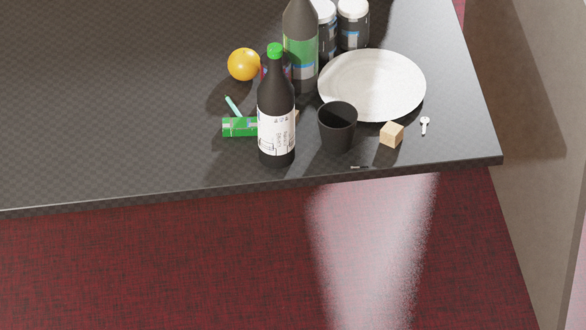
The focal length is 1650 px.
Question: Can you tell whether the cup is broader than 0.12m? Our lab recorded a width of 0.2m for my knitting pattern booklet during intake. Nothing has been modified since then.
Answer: No

